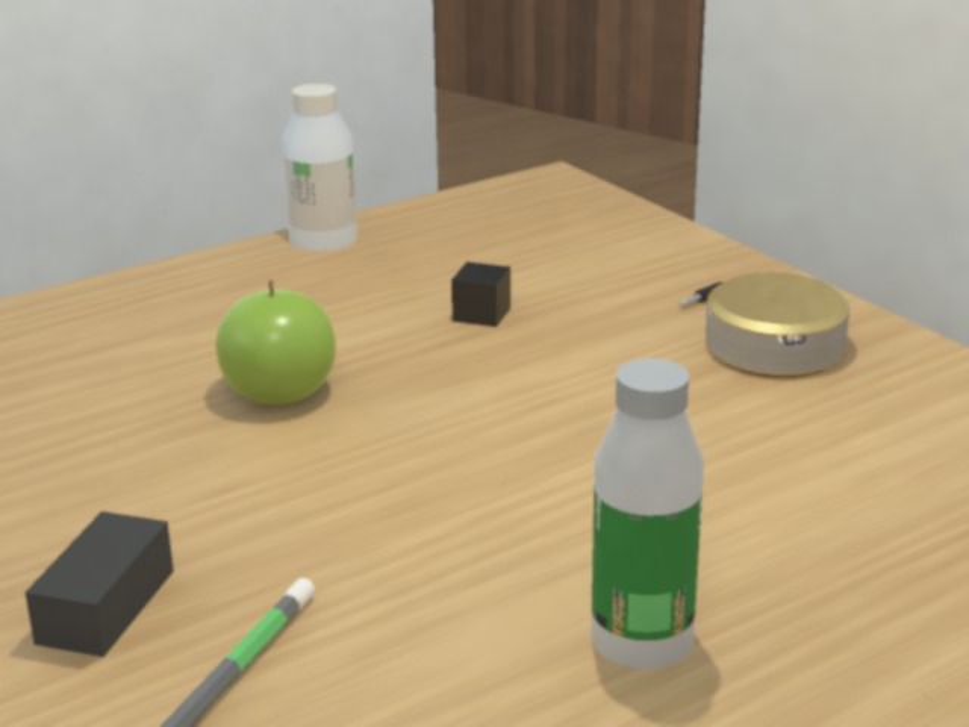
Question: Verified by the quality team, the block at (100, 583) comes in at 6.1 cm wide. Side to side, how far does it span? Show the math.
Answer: Real size ≈ 6.1 cm, as given
So the width is 6.1 cm.
